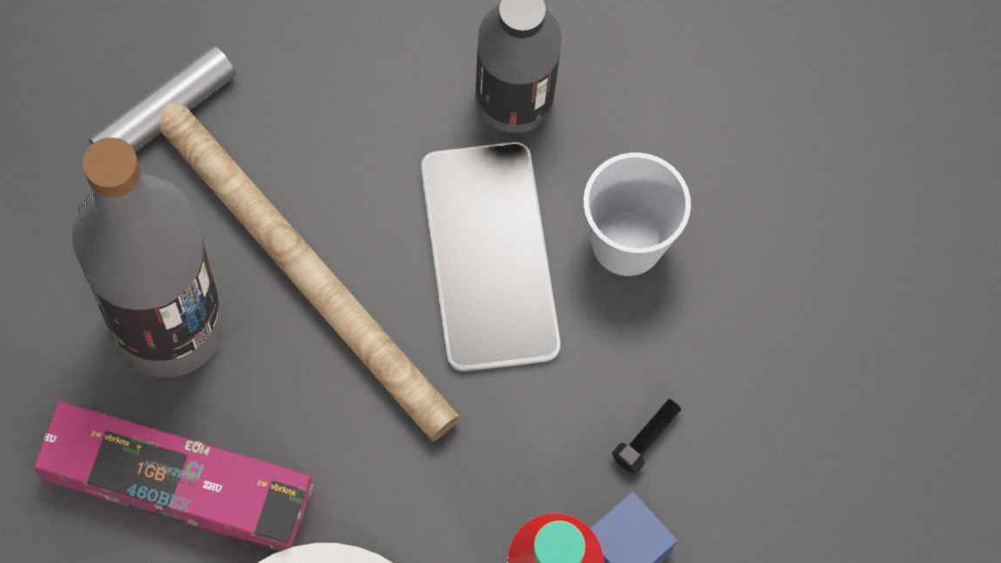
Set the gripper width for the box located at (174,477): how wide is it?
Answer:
roughly 0.05 m
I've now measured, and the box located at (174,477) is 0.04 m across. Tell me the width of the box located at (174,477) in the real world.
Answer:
0.04 m
